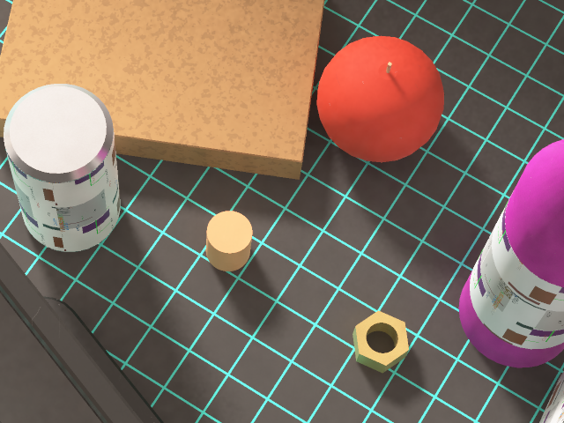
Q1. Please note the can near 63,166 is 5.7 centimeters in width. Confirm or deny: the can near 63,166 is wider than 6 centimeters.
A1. No.

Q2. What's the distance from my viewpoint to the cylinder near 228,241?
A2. 87 centimeters.

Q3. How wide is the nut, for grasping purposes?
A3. 3.3 centimeters.

